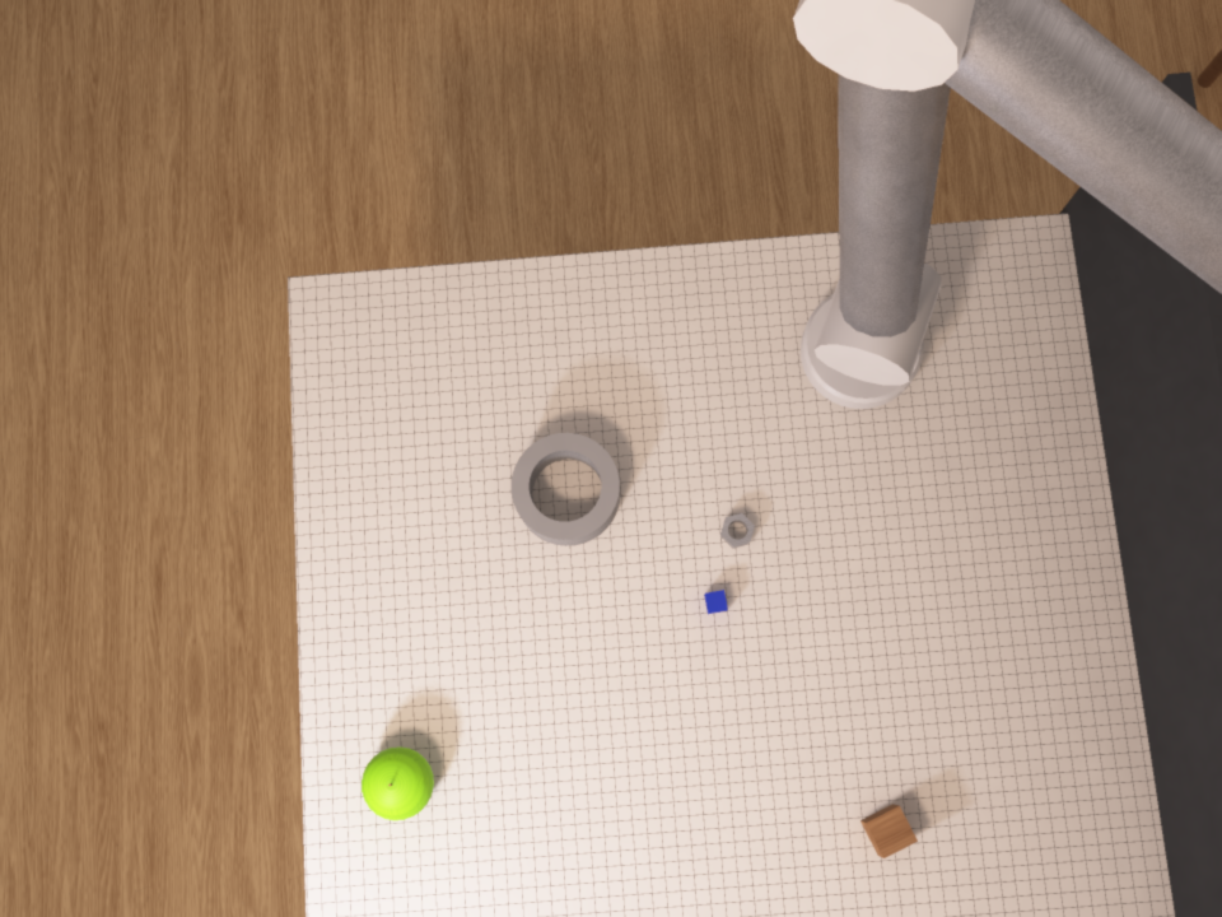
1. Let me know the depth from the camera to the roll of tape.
Roughly 1.43 m
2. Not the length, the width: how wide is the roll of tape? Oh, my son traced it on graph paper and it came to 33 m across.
Roughly 0.11 m. The 33 m figure must have the wrong number or unit.
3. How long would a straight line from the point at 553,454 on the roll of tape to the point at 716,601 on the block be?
Roughly 0.23 m
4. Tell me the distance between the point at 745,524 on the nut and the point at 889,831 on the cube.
Roughly 0.34 m
